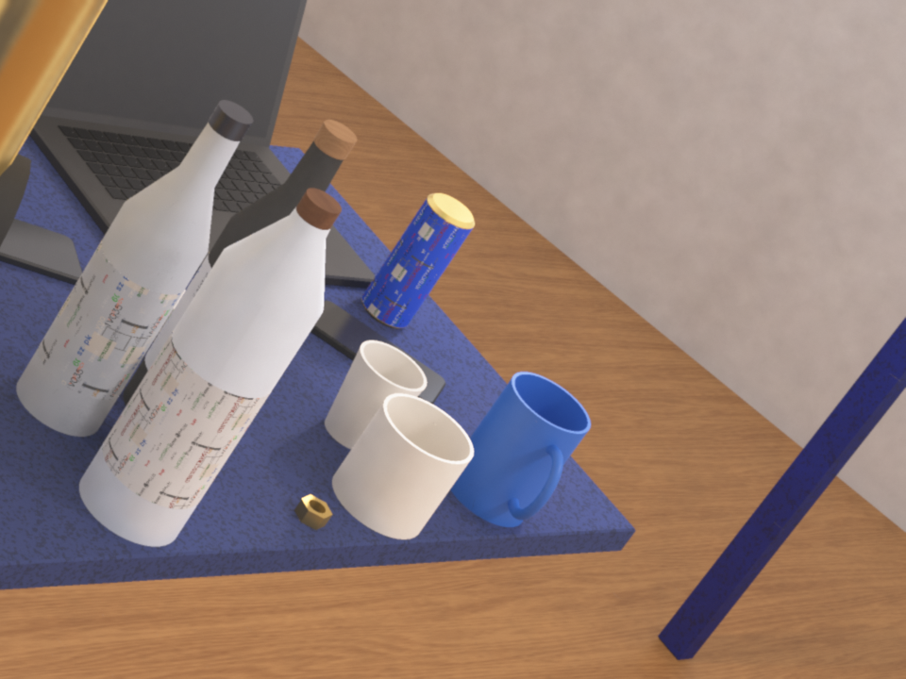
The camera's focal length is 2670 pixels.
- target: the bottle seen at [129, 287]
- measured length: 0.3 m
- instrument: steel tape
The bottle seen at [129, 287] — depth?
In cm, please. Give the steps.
Real span ~ 30.0 cm (from the question)
Opposite edges: (44, 424), (240, 107)
Span in pixels = sqrt((240 - 44)**2 + (424 - 107)**2) = 373 px
Distance = focal length * real span / span in pixels = 2670 * 30.0 / 373 = 214.7 cm
